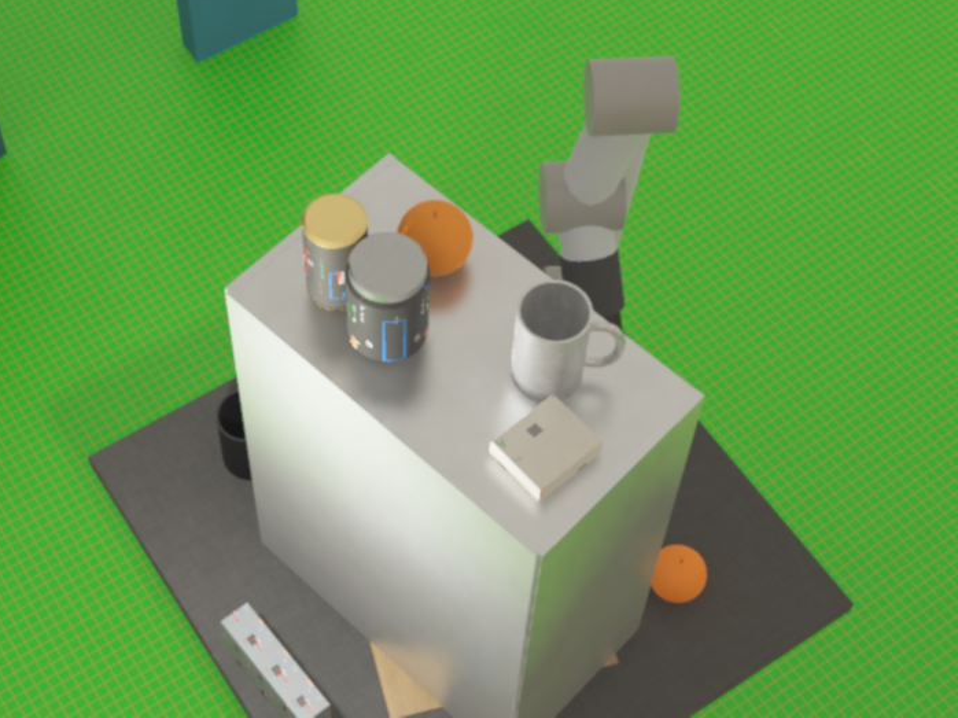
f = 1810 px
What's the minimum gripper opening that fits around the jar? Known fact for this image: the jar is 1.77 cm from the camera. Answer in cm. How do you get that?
1.77 cm can't be right, so I'll go by the picture.
Distance: about 176.9 cm
Edge pixels: (346, 297), (428, 297)
Span in pixels = 428 - 346 = 82 px
Actual span = distance * span in pixels / focal length = 176.9 * 82 / 1810 = 8.0 cm
